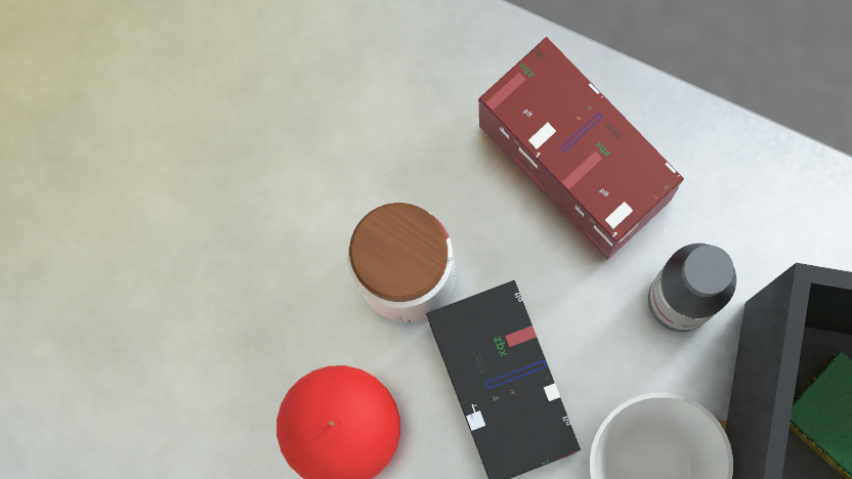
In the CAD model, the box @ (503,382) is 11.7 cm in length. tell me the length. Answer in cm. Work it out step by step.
Actual size ~ 11.7 cm, as given
No estimate is needed, so the answer is 11.7 cm.
